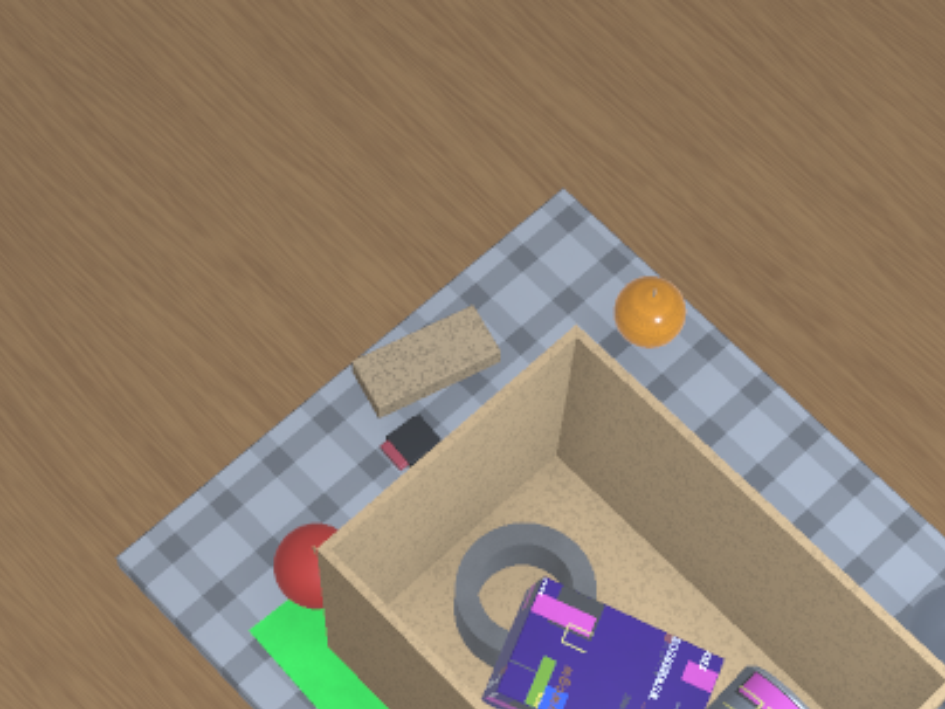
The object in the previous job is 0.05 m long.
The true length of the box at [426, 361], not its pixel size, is 0.12 m.
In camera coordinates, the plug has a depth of 1.69 m.
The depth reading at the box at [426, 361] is 1.7 m.
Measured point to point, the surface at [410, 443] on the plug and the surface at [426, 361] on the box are 0.07 m apart.
